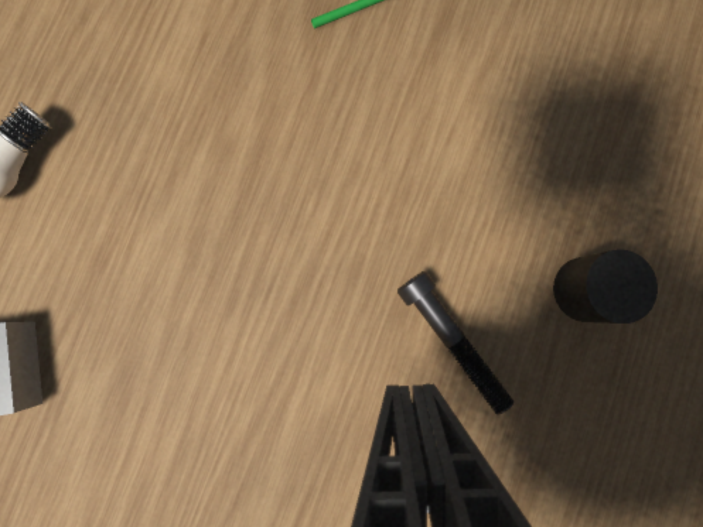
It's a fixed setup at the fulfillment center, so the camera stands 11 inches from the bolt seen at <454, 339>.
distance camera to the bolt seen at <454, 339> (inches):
11
